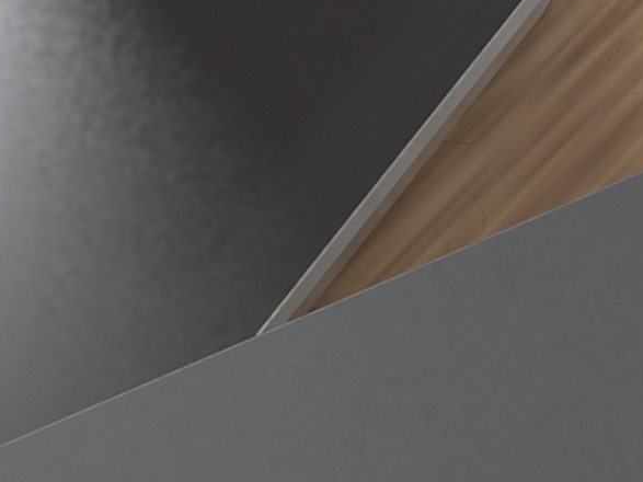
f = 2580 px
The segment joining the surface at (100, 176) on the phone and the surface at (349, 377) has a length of 10.9cm.
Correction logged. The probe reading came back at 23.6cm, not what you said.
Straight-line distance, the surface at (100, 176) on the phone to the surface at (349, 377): 23.6cm.
